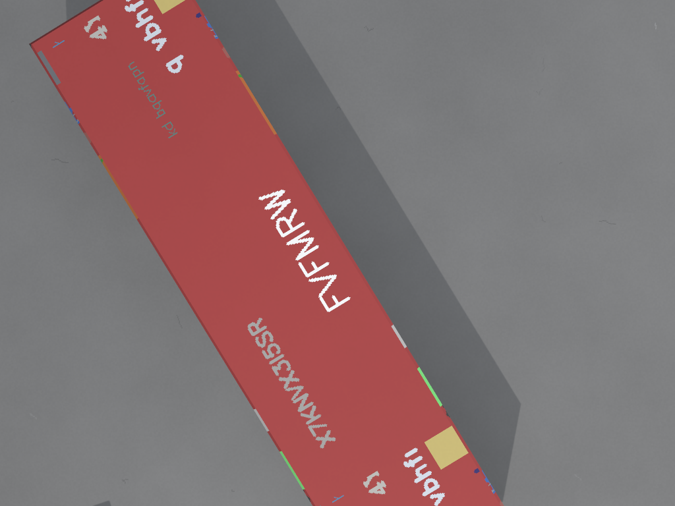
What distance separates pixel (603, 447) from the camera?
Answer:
28 centimetres
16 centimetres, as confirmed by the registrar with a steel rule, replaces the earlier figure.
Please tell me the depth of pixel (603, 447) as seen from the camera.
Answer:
16 centimetres
